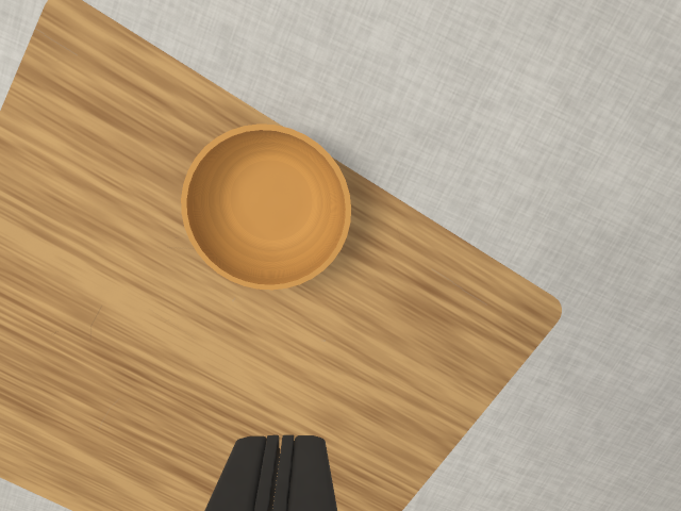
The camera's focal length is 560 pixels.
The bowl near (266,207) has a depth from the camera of 31.6 cm.
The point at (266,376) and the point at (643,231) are 24.3 cm apart.
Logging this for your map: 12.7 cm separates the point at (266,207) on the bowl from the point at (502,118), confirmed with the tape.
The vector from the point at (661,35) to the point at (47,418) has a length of 39.1 cm.
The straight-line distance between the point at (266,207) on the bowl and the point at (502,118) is 12.7 cm.
